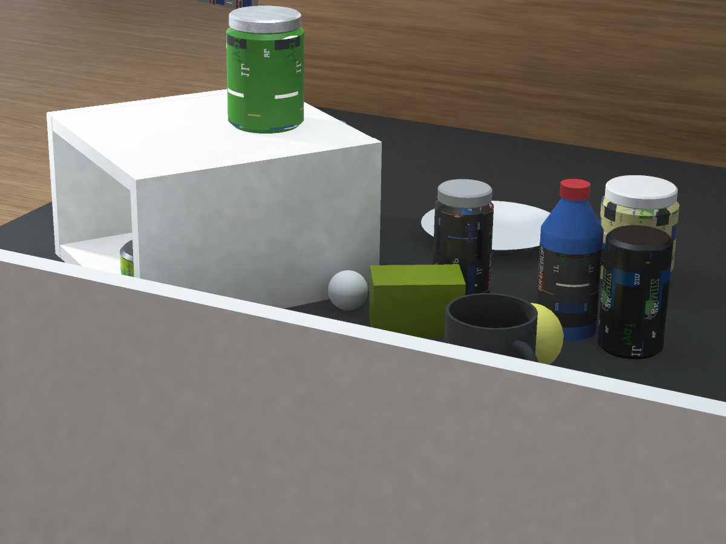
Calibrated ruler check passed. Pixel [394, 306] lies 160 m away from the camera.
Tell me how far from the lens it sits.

It looks closer to 157.6 cm, so I'd double-check that 160 m.

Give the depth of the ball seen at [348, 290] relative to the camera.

162.9 cm.

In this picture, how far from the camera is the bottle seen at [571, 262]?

155.7 cm.

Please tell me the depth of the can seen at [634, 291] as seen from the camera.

151.9 cm.

